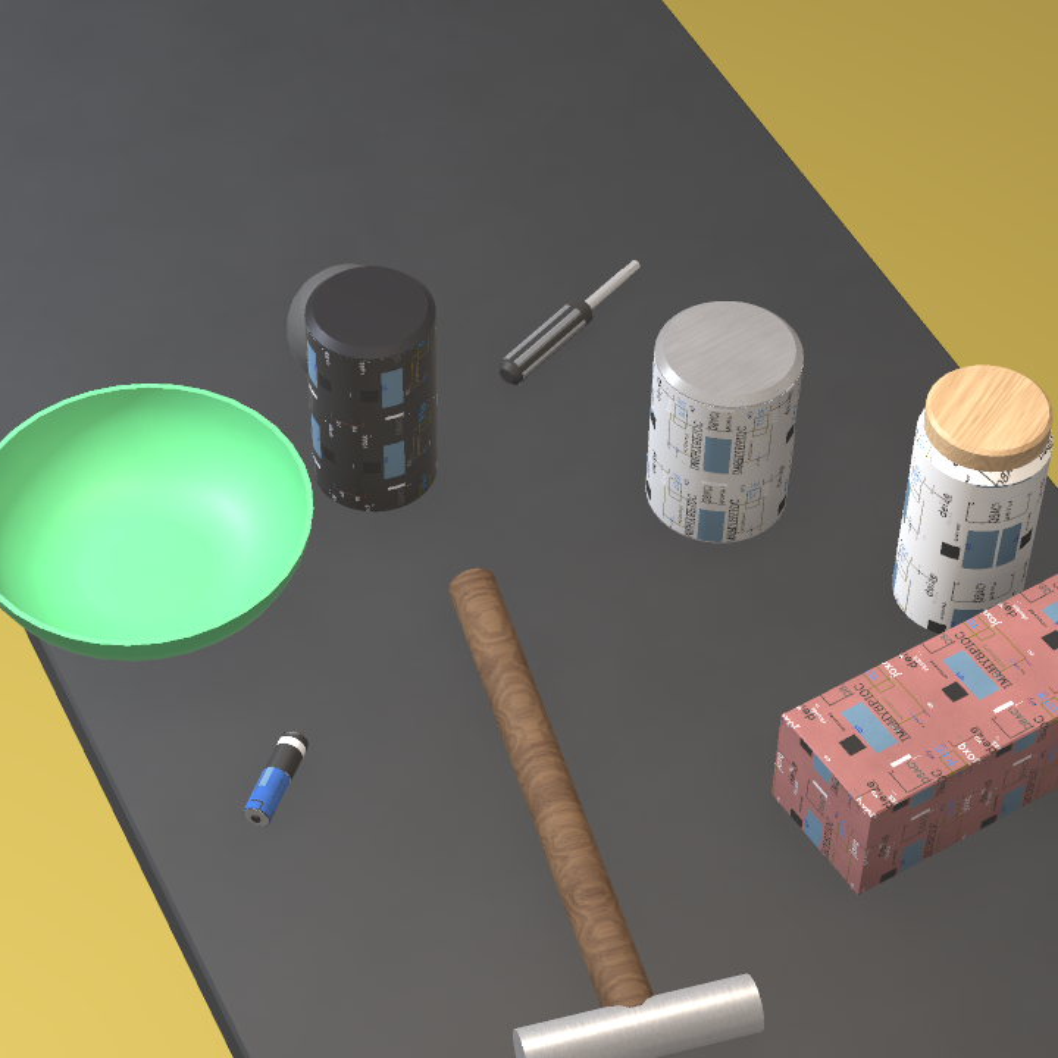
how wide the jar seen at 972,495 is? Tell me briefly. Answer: That'd be about 0.06 meters.
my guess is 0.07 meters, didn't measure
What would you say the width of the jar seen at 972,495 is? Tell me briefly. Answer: Around 0.06 meters, I'd say.
